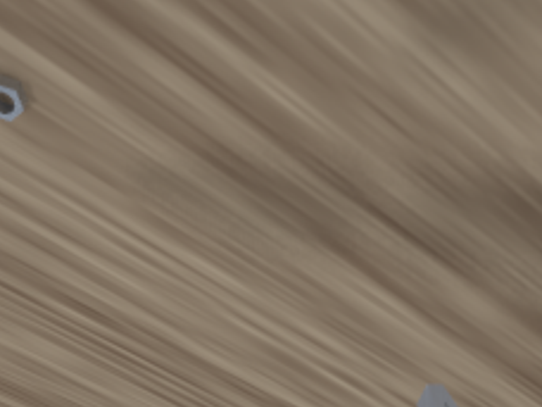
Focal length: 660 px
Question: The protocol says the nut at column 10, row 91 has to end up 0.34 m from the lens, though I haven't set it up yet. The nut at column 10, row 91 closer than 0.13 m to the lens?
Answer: no

